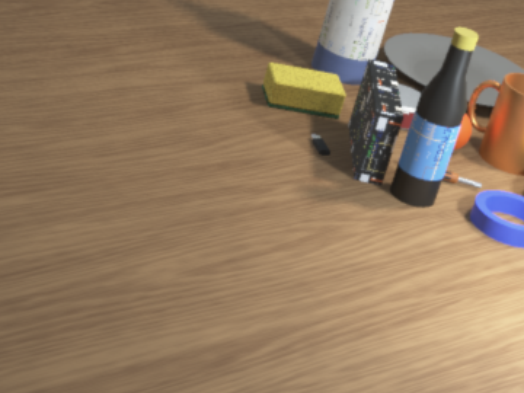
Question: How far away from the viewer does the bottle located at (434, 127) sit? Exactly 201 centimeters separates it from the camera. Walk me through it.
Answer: Distance from the camera ≈ 201.0 cm, as given
So the depth is 201.0 cm.
